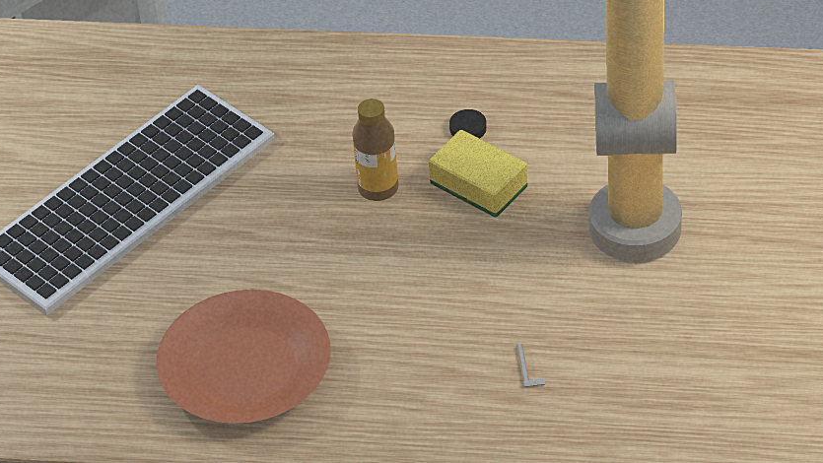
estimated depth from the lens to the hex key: 301 cm
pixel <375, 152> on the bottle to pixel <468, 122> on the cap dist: 17 cm
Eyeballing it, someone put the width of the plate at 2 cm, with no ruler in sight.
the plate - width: 19 cm
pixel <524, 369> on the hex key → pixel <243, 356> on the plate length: 31 cm
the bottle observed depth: 316 cm
